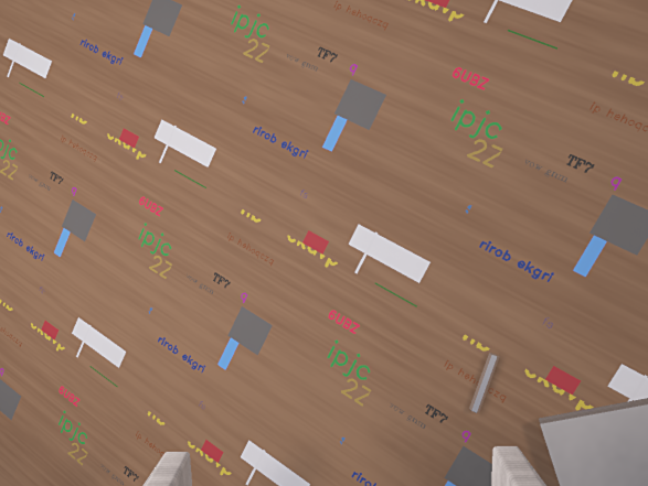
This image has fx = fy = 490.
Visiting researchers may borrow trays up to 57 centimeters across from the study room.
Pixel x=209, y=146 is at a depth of 32 centimeters.
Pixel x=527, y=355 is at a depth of 25 centimeters.
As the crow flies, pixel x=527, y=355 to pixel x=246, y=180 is 19 centimeters.
